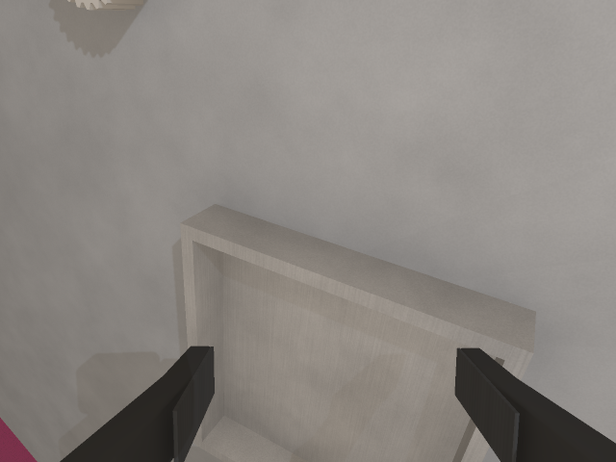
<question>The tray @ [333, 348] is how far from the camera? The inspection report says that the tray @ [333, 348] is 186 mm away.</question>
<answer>186 mm</answer>
